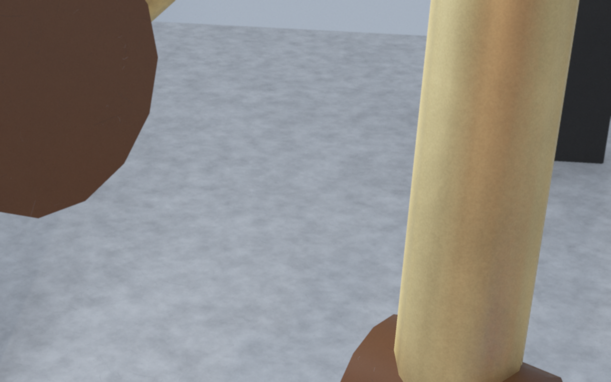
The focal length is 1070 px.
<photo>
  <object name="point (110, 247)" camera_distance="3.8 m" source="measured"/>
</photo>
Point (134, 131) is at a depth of 0.34 m.
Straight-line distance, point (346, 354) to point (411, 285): 2.749 m.
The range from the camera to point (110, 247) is 3.8 m.
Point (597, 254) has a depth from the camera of 3.889 m.
